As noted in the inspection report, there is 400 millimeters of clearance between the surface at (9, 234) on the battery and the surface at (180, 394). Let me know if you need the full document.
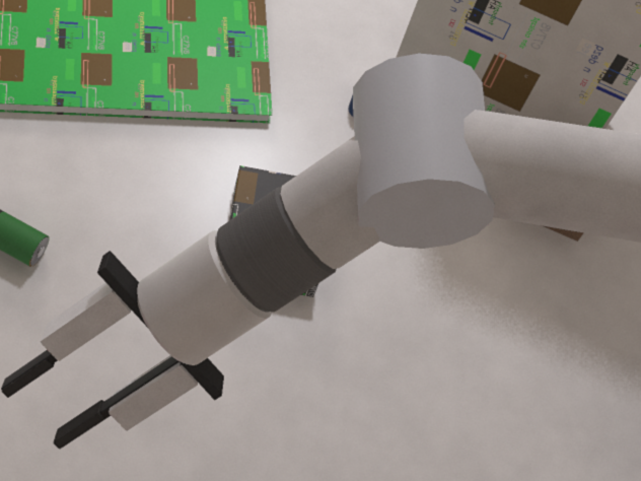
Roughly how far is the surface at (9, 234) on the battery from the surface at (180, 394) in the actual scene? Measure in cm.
40 cm.
